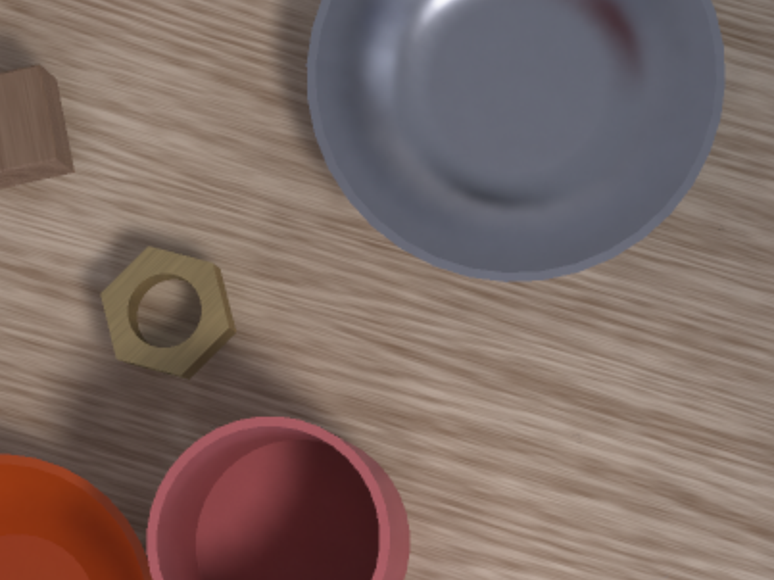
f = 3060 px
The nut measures 4.3 centimetres across.
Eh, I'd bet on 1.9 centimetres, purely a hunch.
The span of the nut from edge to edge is 4.3 centimetres.
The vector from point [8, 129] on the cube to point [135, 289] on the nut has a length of 6.7 centimetres.
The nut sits 101.3 centimetres from the camera.
